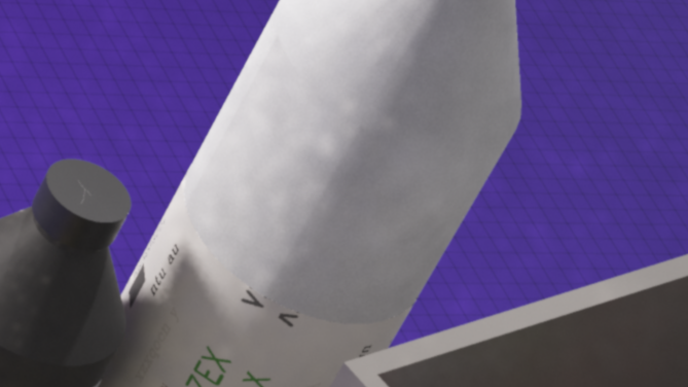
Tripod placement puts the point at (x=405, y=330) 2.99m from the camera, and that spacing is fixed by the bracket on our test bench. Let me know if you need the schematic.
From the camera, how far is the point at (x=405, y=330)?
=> 2.99m
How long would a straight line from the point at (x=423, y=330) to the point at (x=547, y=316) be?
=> 1.41m
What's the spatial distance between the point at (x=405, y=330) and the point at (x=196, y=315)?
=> 1.34m
